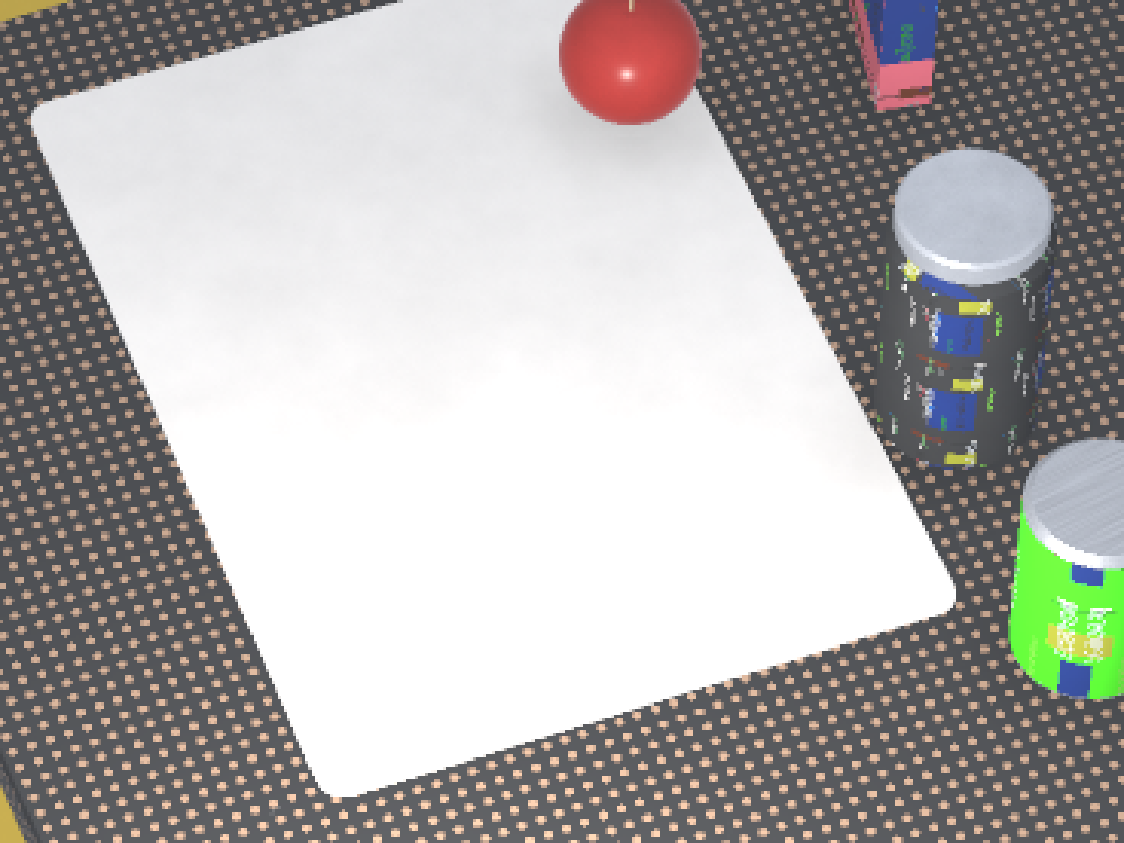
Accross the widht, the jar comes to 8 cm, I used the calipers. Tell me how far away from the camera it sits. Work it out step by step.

Real span ≈ 8.0 cm (as stated)
Edge pixels: (882, 301), (1046, 317)
Apparent span = √((1046 − 882)² + (317 − 301)²) = 165 px
Focal length ≈ 6280 px
Distance from the camera = focal length × real span / apparent span = 6280 × 8.0 / 165 = 304.5 cm
